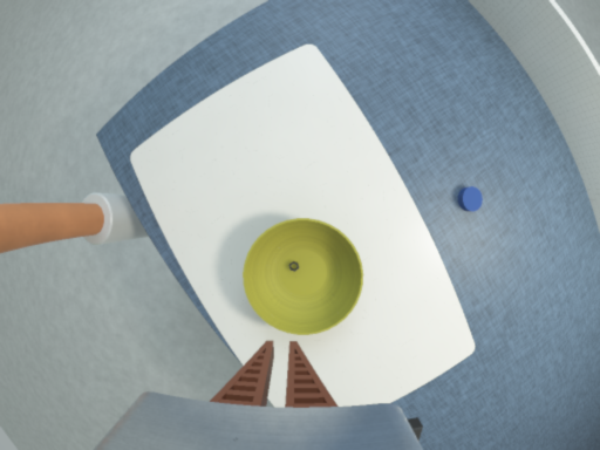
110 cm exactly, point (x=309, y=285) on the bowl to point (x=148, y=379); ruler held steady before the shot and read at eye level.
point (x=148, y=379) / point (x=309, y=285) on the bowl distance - 110 cm
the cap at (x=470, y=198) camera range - 30.7 cm
